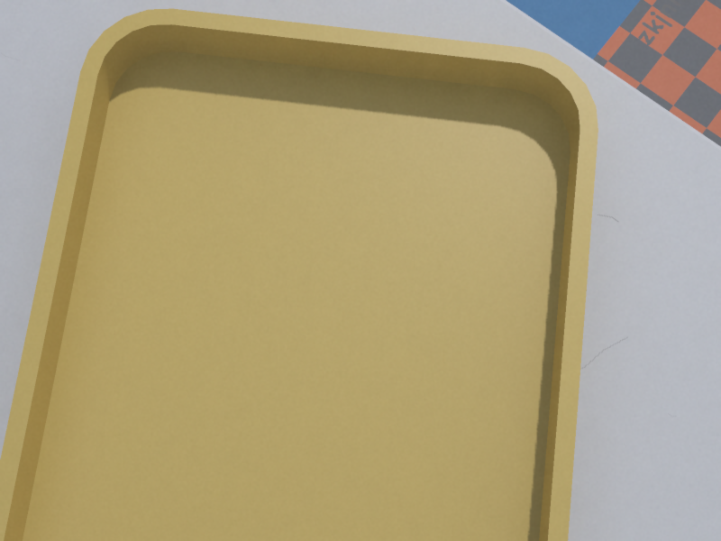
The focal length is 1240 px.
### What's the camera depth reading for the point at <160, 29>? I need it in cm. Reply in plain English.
The point at <160, 29> sits 33.1 cm from the camera.

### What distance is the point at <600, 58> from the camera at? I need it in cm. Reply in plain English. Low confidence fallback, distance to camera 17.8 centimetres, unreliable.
The point at <600, 58> is at a depth of 109.6 cm.

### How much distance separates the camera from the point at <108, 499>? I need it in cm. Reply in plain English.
Measured from the camera, the point at <108, 499> is 30.8 cm away.

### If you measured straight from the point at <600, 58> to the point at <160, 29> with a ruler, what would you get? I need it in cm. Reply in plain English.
A string stretched from the point at <600, 58> to the point at <160, 29> would measure 81.9 cm.

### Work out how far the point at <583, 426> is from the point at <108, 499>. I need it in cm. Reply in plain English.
Measured in 3D, the distance from the point at <583, 426> to the point at <108, 499> is 12.1 cm.

